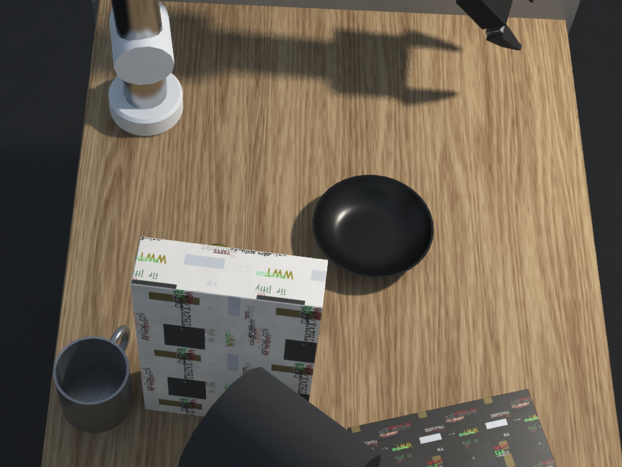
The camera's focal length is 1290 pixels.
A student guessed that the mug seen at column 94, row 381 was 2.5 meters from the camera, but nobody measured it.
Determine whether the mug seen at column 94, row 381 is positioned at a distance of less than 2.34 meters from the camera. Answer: Yep
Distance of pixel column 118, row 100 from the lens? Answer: 1.68 meters
